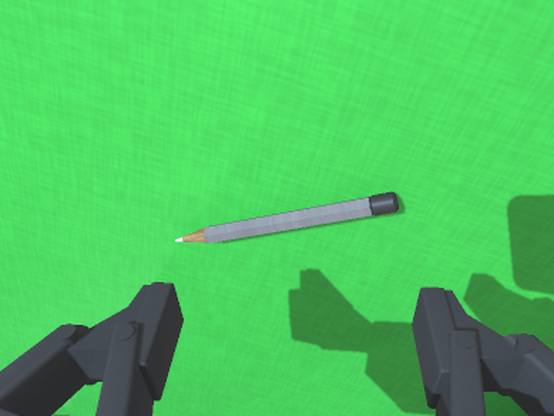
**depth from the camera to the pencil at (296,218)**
18.2 centimetres

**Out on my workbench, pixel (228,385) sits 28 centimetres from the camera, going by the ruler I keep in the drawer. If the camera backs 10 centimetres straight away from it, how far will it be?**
38 centimetres

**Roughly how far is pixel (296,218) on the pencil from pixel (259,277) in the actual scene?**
4.9 centimetres

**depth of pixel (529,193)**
15.9 centimetres

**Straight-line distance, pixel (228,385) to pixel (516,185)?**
20.8 centimetres

